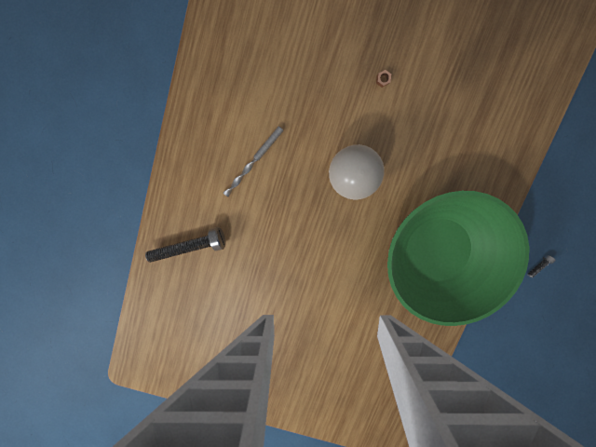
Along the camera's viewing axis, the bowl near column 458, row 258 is 23 centimetres out.
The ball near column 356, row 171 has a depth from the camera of 18 centimetres.
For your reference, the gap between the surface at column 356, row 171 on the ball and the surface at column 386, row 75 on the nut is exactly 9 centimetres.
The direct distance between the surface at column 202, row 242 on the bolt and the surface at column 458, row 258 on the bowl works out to 22 centimetres.
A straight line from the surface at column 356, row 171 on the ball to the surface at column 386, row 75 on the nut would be 9 centimetres long.
